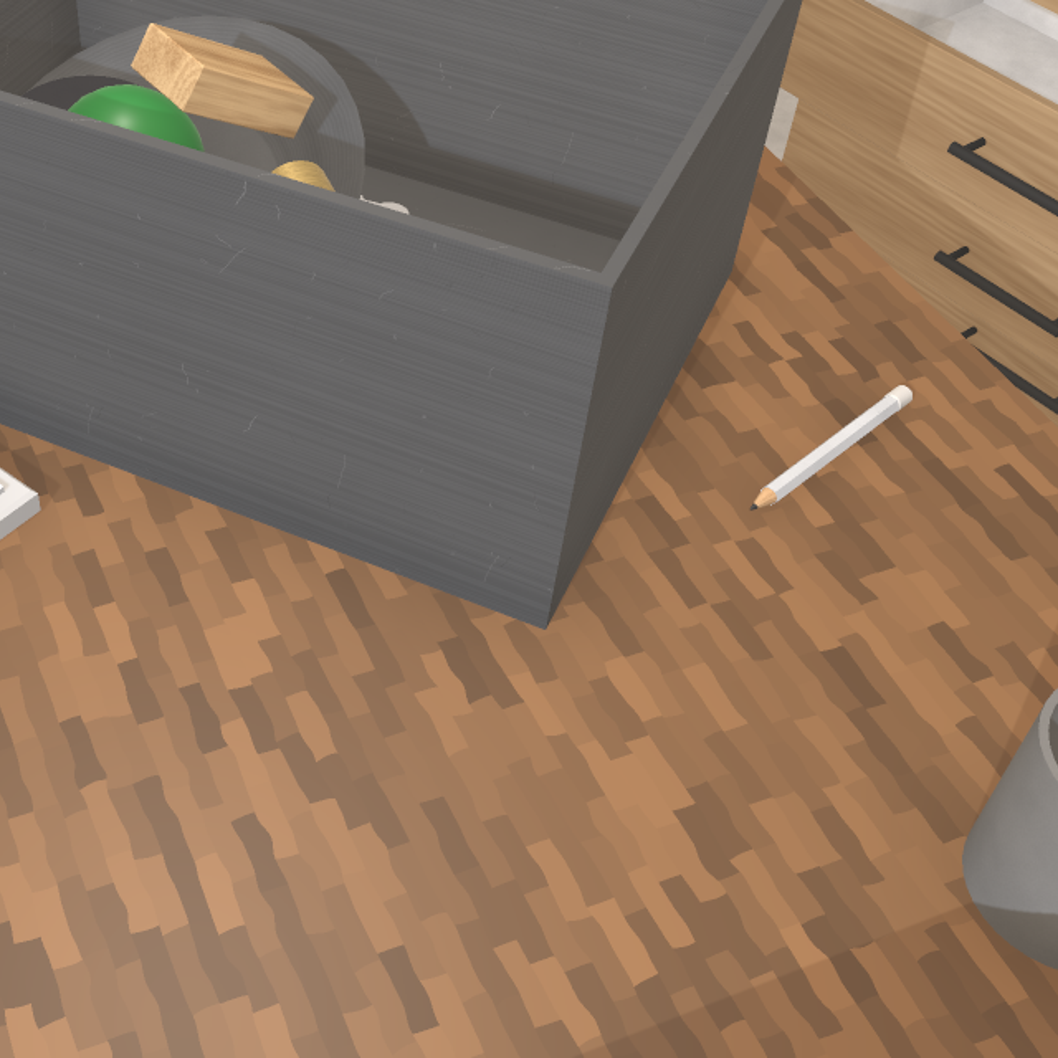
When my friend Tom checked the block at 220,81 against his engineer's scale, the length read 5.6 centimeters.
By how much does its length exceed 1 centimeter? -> Going by the figure you gave, it's 4.6 centimeters.
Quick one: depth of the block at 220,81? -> That's 47.1 centimeters.
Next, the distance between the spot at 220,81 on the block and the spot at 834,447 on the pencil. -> 22 centimeters
